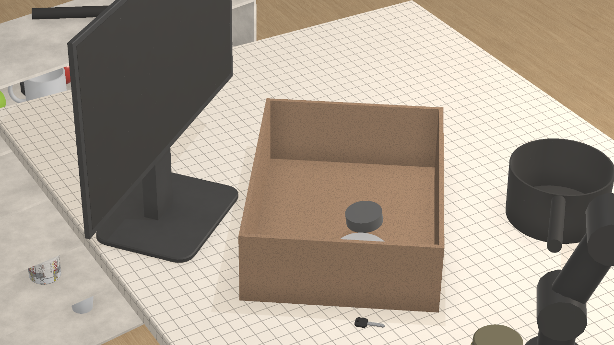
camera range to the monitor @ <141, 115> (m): 2.1
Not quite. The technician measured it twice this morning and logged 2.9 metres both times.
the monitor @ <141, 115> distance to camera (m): 2.9
